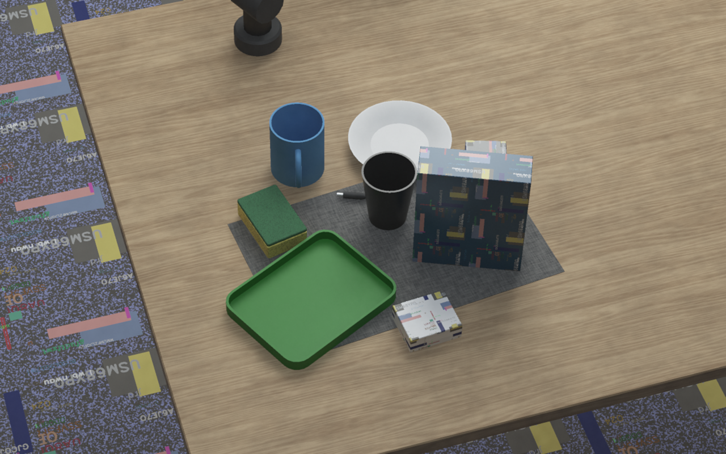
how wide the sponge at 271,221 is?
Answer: Around 0.08 meters, I'd say.
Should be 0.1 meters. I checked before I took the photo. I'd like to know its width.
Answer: 0.1 meters wide.
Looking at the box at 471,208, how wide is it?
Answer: 0.22 meters wide.
